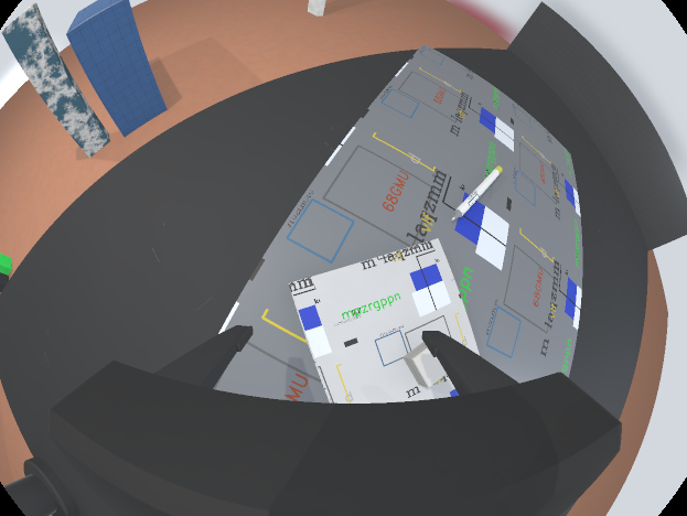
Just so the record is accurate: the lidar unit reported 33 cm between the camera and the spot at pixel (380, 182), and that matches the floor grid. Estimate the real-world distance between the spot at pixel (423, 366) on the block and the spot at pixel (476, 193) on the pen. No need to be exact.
27 cm.
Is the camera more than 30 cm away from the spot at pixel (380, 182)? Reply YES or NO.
YES.
